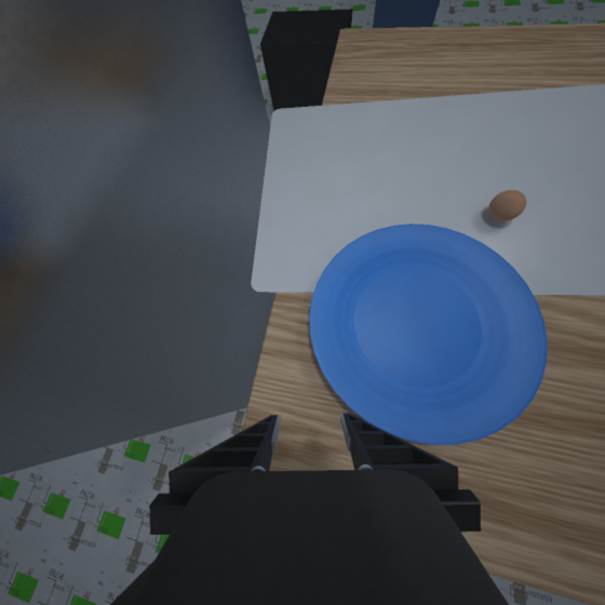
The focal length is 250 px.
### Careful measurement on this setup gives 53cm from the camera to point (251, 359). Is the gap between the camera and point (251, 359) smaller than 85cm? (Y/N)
Y.

